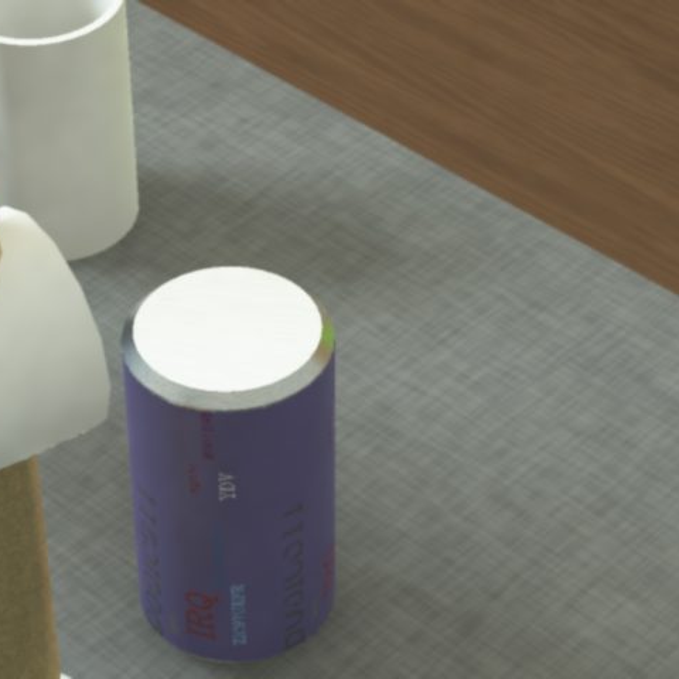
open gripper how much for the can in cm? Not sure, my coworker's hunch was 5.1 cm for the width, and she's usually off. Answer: 6.4
